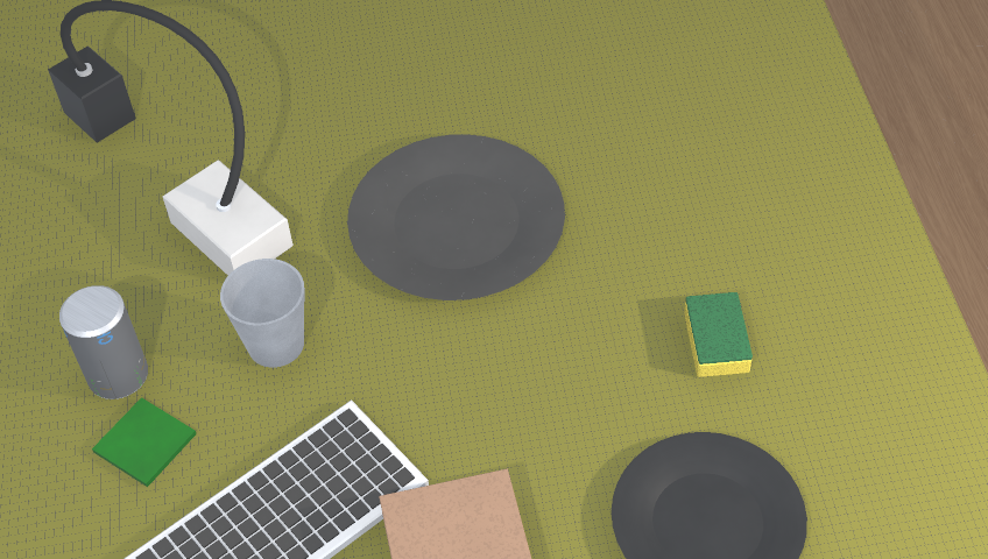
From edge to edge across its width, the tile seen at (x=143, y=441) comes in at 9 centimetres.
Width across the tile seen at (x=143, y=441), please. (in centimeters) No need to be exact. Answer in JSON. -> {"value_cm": 9}
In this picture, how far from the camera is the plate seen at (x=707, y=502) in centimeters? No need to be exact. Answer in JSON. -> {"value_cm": 178}
